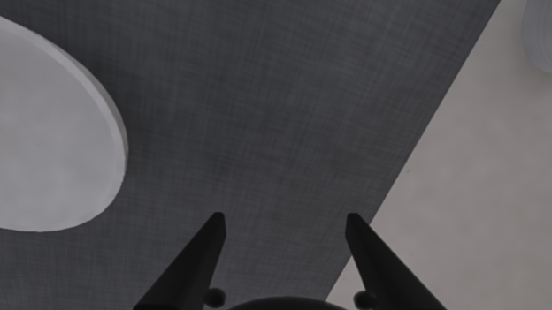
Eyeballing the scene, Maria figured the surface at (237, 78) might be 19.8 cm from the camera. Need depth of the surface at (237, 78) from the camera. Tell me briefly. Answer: It's about 10.3 cm away.
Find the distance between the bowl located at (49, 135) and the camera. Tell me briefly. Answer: Roughly 10.1 cm from the viewpoint.
